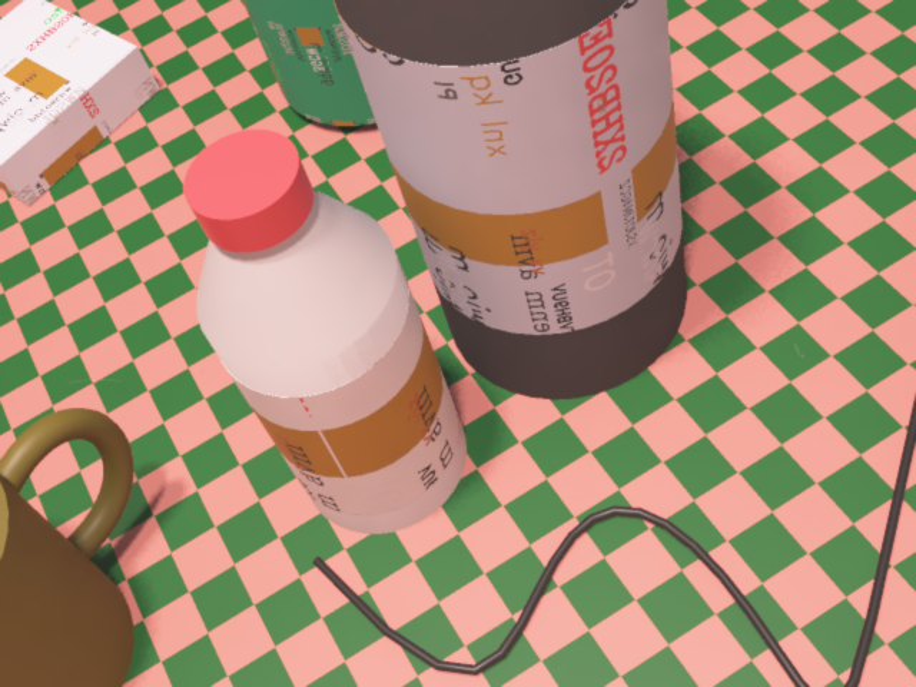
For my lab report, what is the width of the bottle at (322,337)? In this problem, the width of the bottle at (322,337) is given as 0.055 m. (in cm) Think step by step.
True span ~ 5.5 cm (from the question)
There's nothing to calculate: the width is 5.5 cm.
